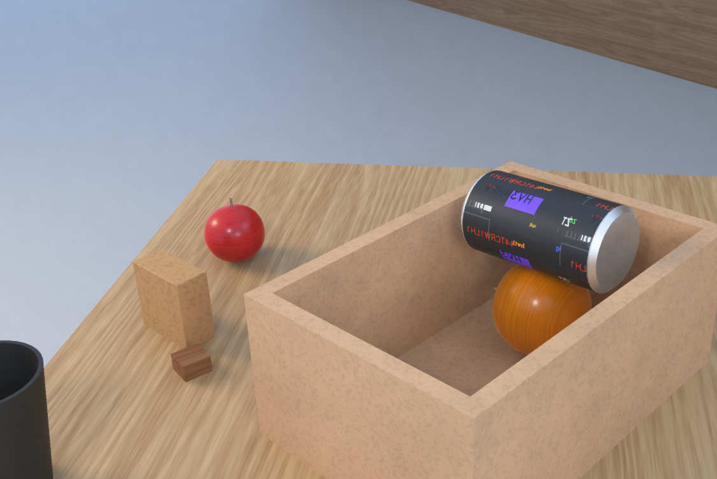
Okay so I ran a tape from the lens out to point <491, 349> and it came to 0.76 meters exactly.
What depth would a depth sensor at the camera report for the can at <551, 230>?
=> around 0.662 meters
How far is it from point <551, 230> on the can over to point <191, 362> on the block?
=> around 0.302 meters
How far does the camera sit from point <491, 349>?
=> 0.76 meters
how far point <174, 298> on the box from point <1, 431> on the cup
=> around 0.209 meters
